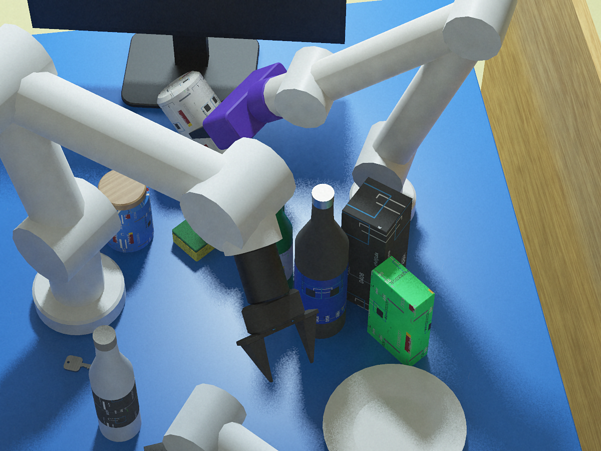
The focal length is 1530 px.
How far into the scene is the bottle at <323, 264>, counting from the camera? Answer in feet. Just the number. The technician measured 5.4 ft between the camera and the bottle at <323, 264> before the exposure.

5.4

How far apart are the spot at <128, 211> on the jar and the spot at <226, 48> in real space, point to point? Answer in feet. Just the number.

1.1

